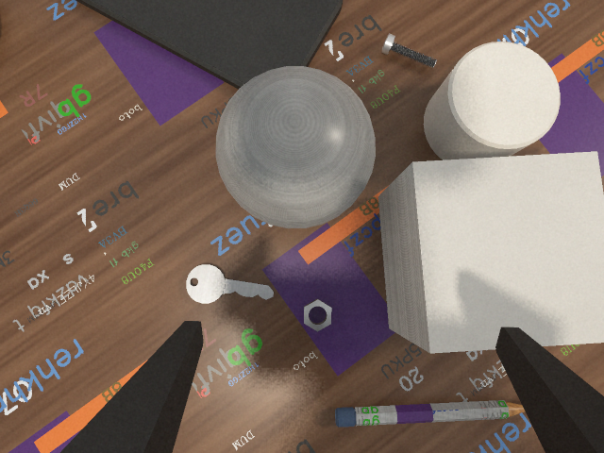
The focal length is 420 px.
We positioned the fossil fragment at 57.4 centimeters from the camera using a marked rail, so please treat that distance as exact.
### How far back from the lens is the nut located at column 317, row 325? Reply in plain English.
The nut located at column 317, row 325 sits 19.5 centimeters from the camera.

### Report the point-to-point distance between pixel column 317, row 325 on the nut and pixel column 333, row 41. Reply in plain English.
Straight-line distance, pixel column 317, row 325 on the nut to pixel column 333, row 41: 14.5 centimeters.

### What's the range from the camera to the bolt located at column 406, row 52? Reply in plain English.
The distance between the lens and the bolt located at column 406, row 52 is 21.2 centimeters.

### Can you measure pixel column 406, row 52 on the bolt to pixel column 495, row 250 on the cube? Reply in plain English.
In the real scene, pixel column 406, row 52 on the bolt and pixel column 495, row 250 on the cube are separated by 12 centimeters, point to point.

